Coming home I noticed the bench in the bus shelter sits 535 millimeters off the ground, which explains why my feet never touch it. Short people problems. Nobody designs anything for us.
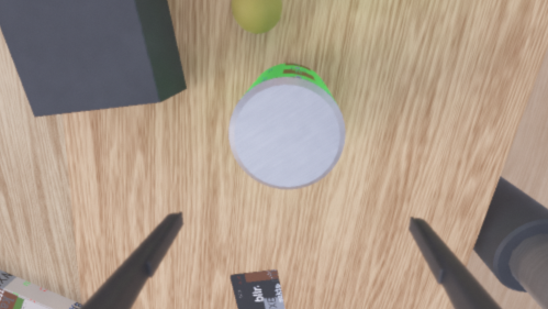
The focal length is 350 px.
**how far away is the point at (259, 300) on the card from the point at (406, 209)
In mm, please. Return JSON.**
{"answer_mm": 195}

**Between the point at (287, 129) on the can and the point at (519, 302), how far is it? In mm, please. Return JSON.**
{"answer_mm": 1392}

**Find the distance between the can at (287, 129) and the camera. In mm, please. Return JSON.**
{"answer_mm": 216}

